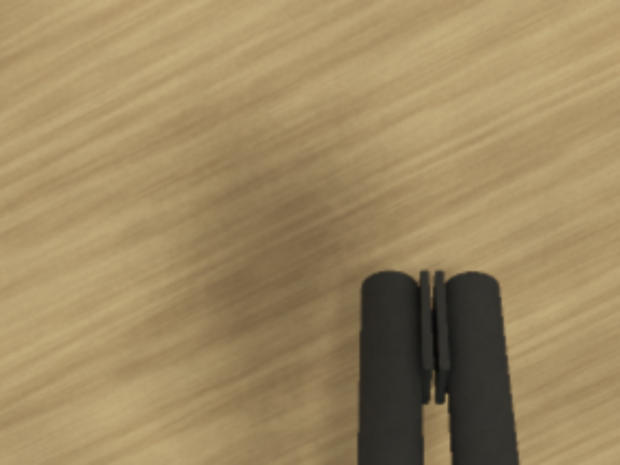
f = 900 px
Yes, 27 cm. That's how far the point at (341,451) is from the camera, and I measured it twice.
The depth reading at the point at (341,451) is 27 cm.
